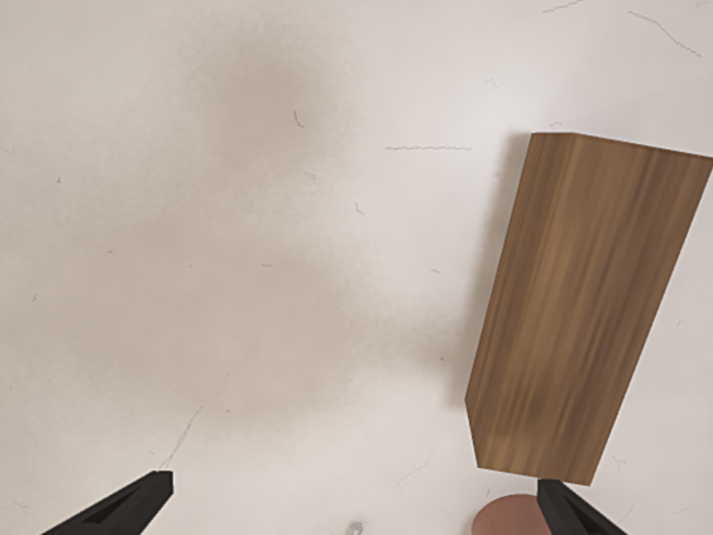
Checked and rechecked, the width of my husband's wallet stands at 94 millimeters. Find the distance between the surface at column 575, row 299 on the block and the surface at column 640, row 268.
about 17 millimeters

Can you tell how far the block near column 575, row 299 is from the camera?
about 106 millimeters

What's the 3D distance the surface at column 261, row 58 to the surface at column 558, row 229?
about 98 millimeters

